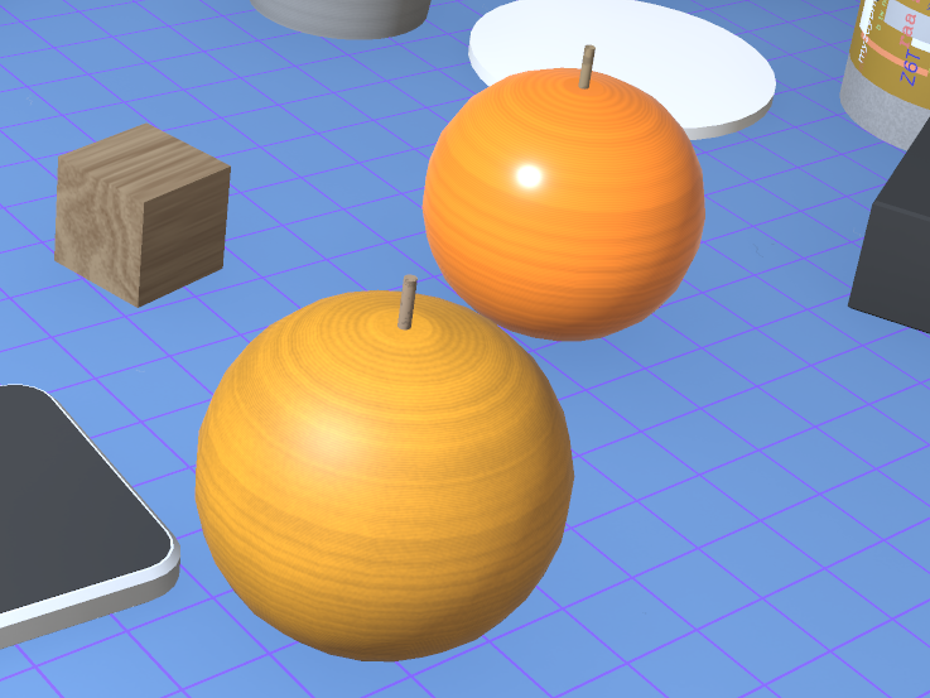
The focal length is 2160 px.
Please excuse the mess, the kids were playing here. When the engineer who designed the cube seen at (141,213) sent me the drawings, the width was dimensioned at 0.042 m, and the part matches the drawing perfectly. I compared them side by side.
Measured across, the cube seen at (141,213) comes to 0.042 m.
